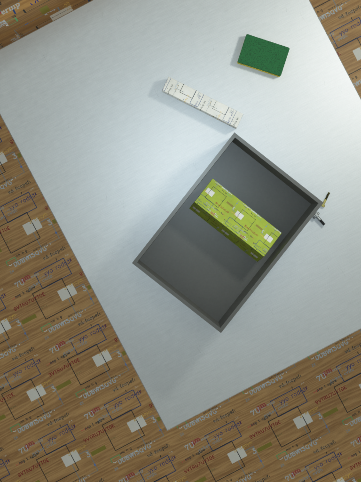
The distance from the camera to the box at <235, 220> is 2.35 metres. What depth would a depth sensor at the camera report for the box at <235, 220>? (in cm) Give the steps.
Distance = 235.0 cm (from the question)
So the depth is 235.0 cm.
